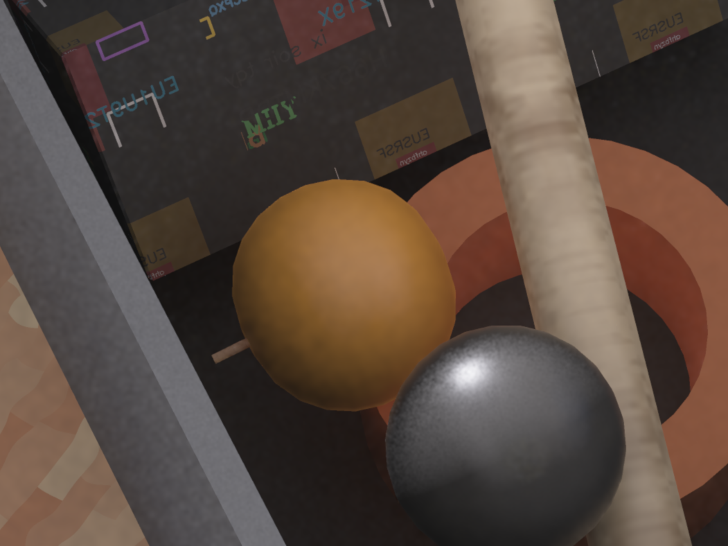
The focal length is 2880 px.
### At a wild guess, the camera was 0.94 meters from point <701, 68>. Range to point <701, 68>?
0.874 meters.

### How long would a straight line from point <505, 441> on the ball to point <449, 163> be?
0.22 meters.

